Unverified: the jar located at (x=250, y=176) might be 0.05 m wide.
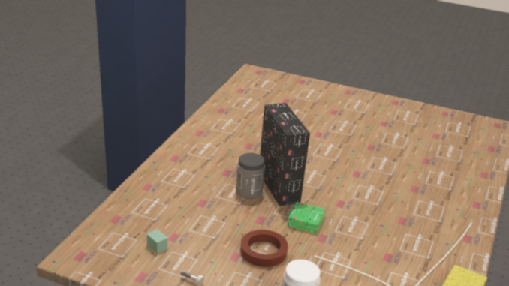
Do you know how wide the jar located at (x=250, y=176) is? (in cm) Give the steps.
Depth ~ 177.6 cm
Opposite edges: (236, 174), (264, 177)
Span in the image = sqrt((264 - 236)**2 + (177 - 174)**2) = 28 px
Focal length ~ 700 px
True span = depth * span in the image / focal length = 177.6 * 28 / 700 = 7.1 cm
